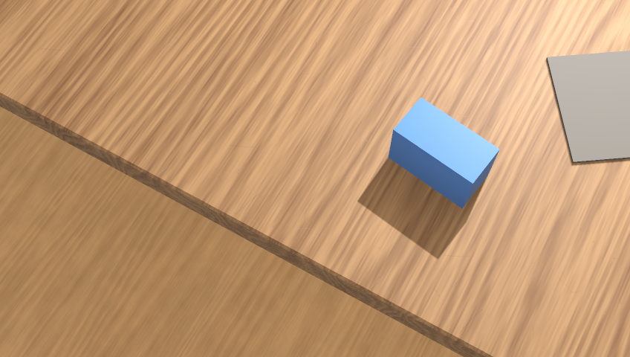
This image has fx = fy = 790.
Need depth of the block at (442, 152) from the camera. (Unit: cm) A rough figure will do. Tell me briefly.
The z-distance from the camera to the block at (442, 152) is 53 centimetres.
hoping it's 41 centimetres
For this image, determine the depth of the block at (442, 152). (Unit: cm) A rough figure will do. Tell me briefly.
Seen from the camera, the block at (442, 152) lies at a depth of 53 centimetres.
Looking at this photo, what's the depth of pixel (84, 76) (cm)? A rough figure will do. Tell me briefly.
Along the camera's viewing axis, pixel (84, 76) is 61 centimetres out.
